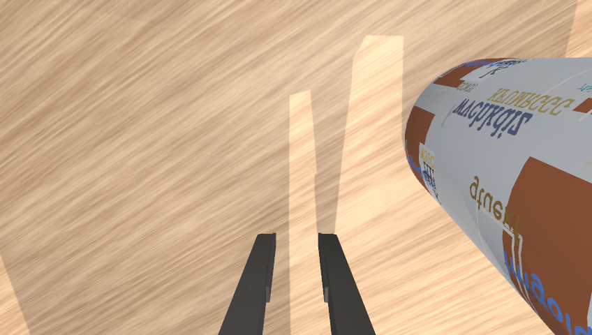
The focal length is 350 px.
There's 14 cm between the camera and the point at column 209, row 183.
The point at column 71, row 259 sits 15.3 cm from the camera.
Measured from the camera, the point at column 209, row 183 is 14 cm away.
